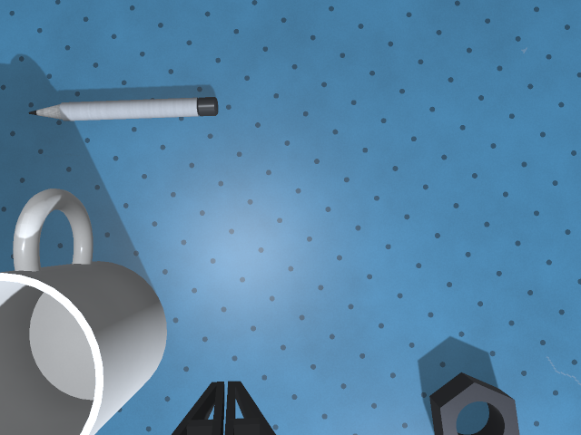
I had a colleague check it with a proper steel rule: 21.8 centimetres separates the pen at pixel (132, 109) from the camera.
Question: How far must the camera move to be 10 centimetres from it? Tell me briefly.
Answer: Going by the figure you gave, it's 11.8 centimetres.

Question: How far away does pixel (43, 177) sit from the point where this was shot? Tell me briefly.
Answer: Pixel (43, 177) has a depth from the camera of 22.5 centimetres.

